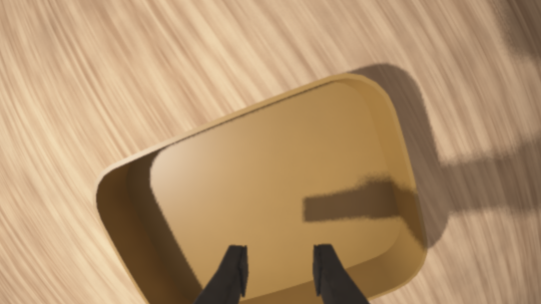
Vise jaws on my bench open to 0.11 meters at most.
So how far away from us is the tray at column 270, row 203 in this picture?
0.212 meters.
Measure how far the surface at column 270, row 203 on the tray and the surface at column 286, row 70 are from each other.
0.093 meters.
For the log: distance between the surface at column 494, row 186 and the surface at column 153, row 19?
0.301 meters.
